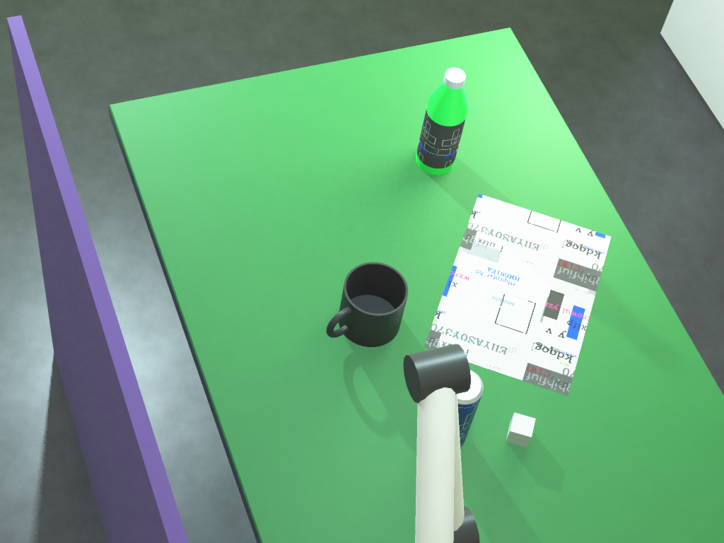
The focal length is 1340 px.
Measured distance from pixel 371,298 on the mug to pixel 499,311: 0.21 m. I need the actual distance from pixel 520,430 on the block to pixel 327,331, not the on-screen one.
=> 0.33 m
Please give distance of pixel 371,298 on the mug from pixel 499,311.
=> 0.21 m
